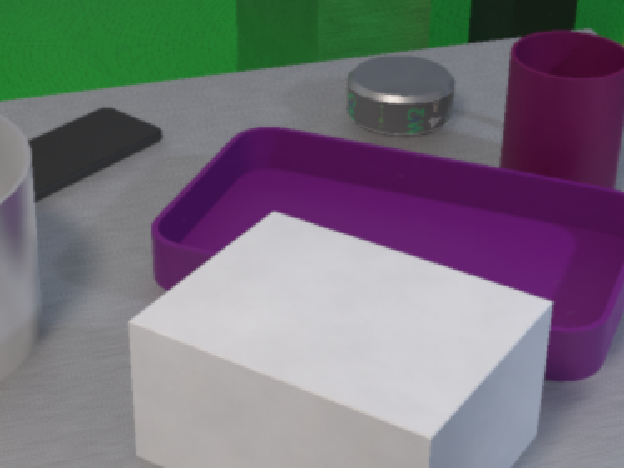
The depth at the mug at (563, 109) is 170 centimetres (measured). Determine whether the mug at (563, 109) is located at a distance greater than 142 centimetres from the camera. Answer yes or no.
Yes.
